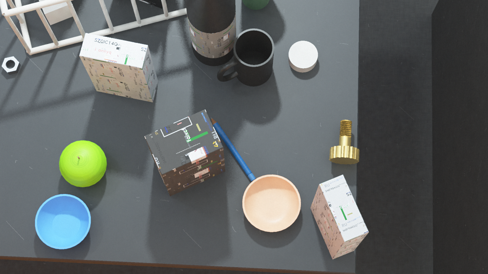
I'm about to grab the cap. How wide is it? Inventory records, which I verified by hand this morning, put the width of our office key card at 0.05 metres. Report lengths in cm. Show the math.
Distance ≈ 154.6 cm
Endpoints: (288, 54), (317, 59)
Size in pixels = √((317 - 288)² + (59 - 54)²) = 29 px
Focal length ≈ 920 px
Real size = distance · size in pixels / focal length = 154.6 · 29 / 920 = 4.9 cm
